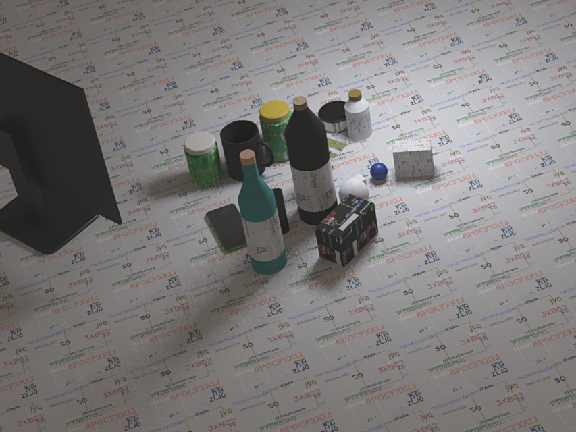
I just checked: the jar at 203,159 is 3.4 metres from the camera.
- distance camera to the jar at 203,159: 3.4 metres
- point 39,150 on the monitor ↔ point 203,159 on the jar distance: 0.38 metres
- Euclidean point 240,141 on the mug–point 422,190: 0.45 metres
